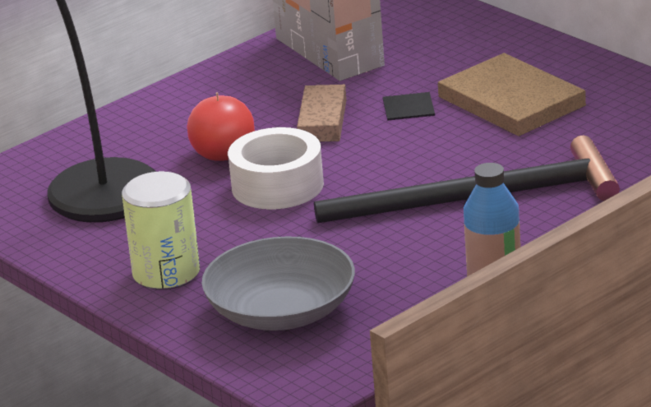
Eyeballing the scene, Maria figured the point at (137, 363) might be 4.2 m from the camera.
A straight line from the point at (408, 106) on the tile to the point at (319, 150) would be 0.2 m long.
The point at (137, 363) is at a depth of 3.7 m.
